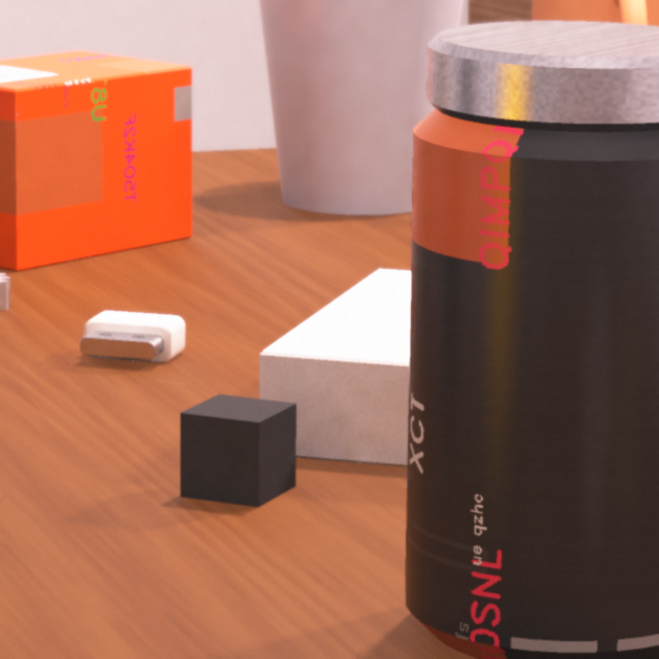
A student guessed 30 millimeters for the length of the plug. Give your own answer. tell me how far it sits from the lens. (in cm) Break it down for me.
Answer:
True size: about 3.0 cm
Opposite edges: (83, 333), (185, 340)
Apparent size = sqrt((185 - 83)^2 + (340 - 333)^2) = 102 px
Focal length: about 3110 px
Depth = focal length * true size / apparent size = 3110 * 3.0 / 102 = 91.5 cm
